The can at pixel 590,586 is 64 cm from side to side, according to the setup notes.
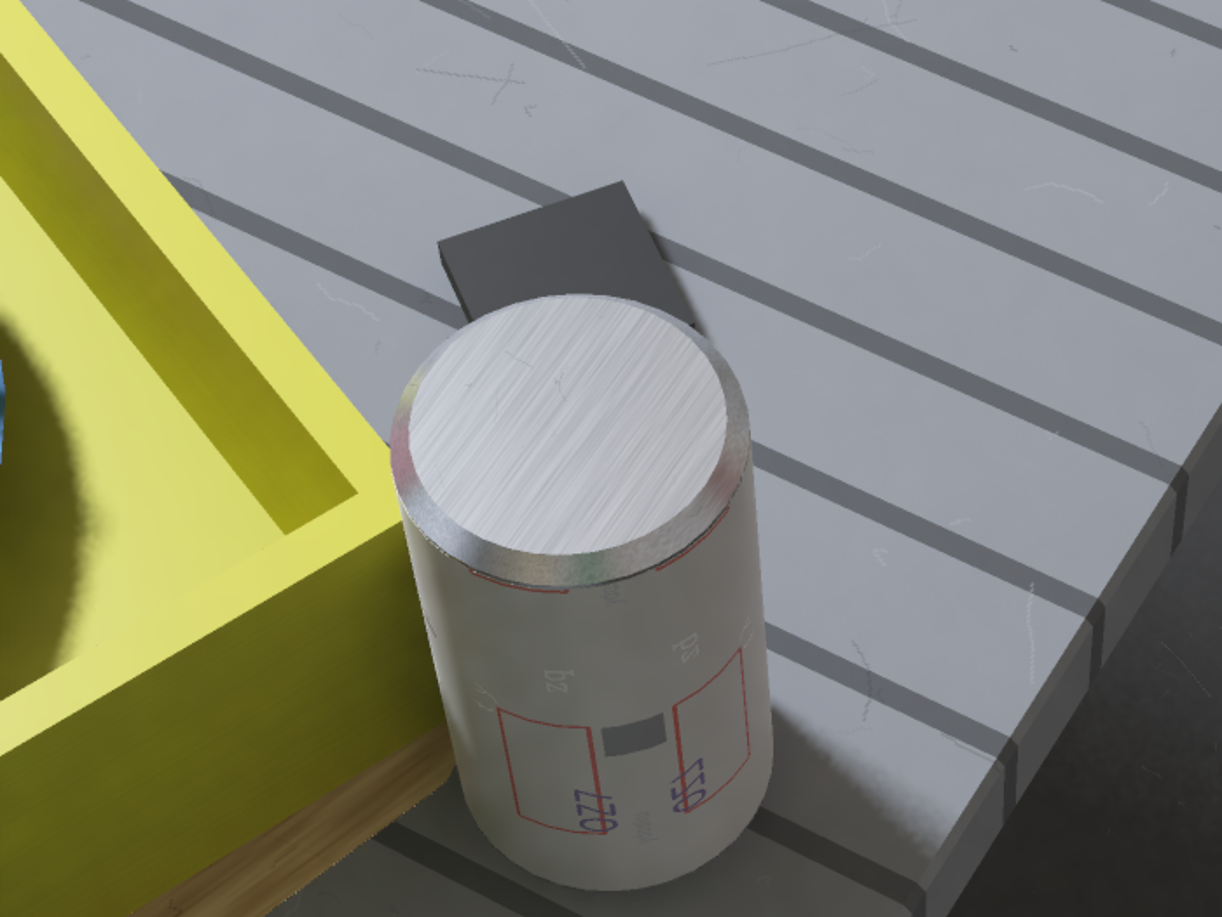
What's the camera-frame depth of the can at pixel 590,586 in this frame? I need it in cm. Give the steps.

64 cm can't be right, so I'll go by the picture.
Real size ≈ 6.4 cm
Edge pixels: (423, 608), (760, 578)
Size in pixels = √((760 - 423)² + (608 - 578)²) = 338 px
Focal length ≈ 3500 px
Depth = focal length · real size / size in pixels = 3500 · 6.4 / 338 = 66.3 cm
